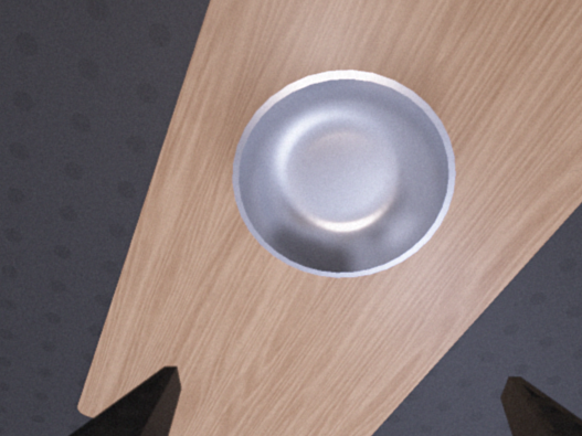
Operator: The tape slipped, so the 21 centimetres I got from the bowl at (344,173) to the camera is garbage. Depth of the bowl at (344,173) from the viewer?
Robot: 20.9 centimetres
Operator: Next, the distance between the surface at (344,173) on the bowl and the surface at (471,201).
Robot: 7.4 centimetres
